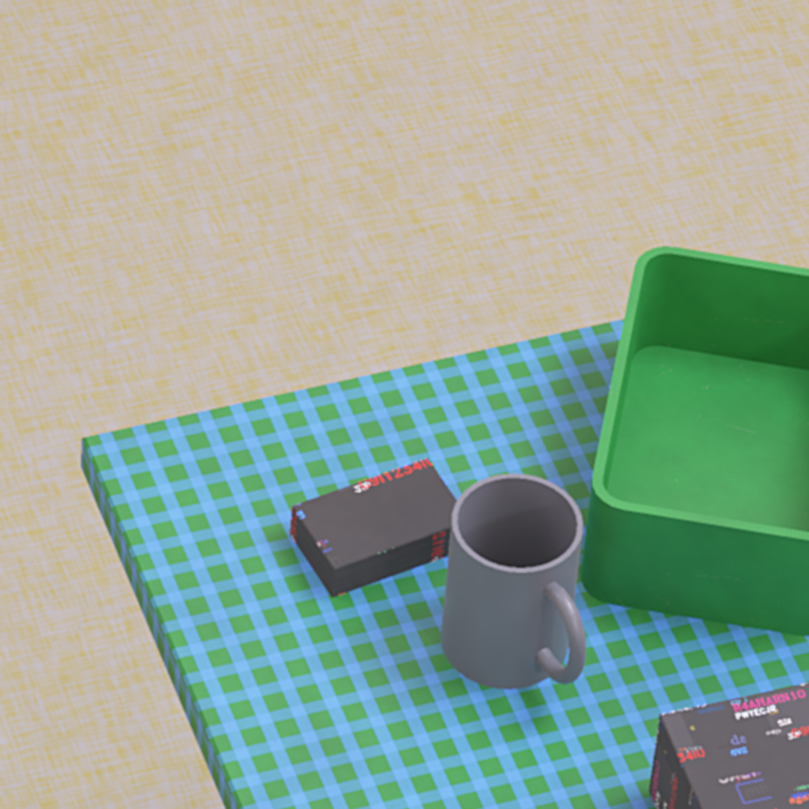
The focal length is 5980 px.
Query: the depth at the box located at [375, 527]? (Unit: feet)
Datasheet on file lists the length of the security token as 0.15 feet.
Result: Somewhere near 11.4 feet.
